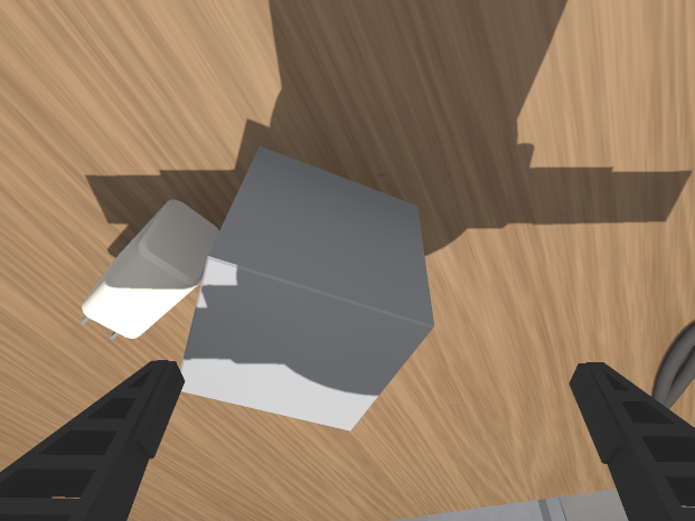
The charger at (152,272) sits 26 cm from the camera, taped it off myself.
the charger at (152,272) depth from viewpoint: 26 cm
